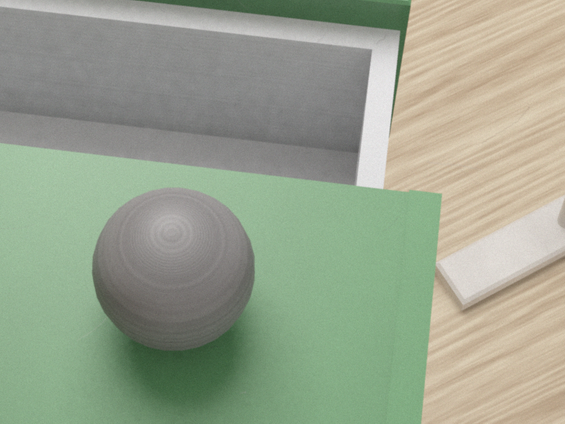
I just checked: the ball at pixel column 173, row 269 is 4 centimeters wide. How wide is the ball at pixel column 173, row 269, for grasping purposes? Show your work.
Actual span ≈ 4.0 cm (from the question)
There's nothing to calculate: the width is 4.0 cm.
